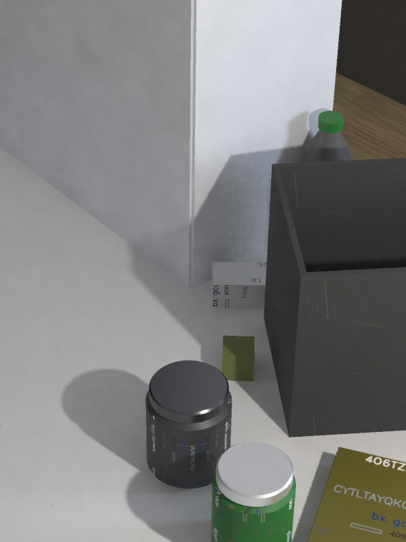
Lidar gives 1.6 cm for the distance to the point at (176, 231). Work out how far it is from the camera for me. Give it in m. About 1.6m, going by the photo. Is 1.6 cm a typo?
